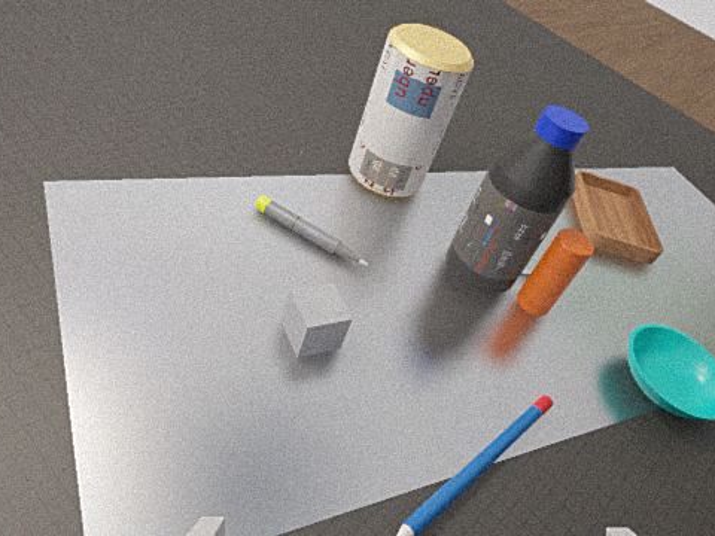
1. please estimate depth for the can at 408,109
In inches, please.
~17 inches
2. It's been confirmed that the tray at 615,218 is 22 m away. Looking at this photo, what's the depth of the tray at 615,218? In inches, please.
It looks closer to 22 inches, so I'd double-check that 22 m.
